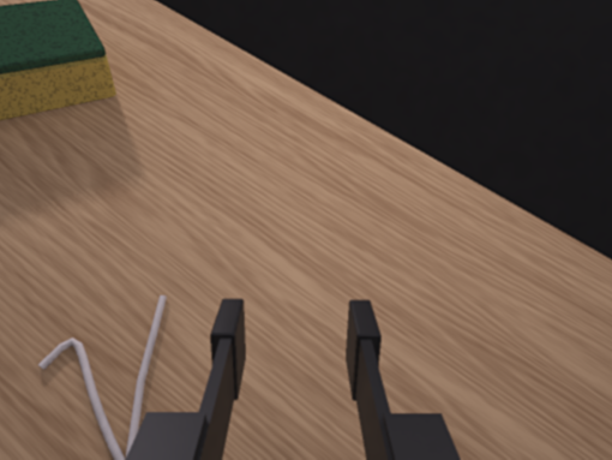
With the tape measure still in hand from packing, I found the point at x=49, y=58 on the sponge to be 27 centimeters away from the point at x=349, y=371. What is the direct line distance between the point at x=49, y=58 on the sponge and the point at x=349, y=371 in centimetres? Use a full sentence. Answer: The vector from the point at x=49, y=58 on the sponge to the point at x=349, y=371 has a length of 27 centimeters.
